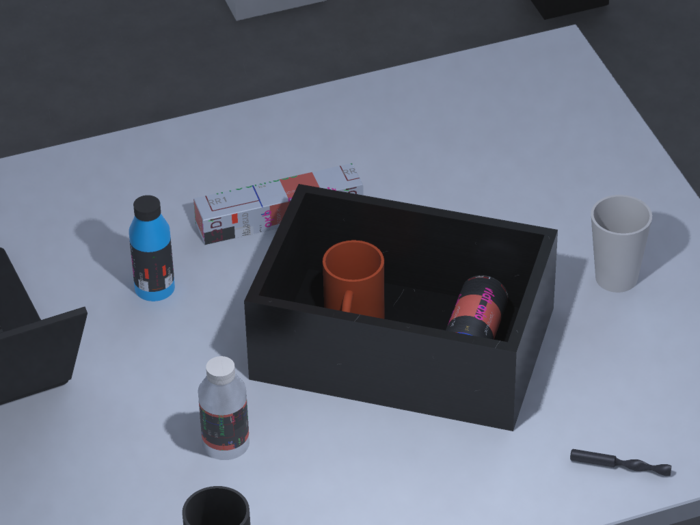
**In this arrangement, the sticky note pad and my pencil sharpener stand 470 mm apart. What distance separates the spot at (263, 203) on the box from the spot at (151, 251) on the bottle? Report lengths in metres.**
Roughly 0.18 m

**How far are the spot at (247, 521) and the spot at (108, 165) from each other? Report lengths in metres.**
Roughly 0.71 m

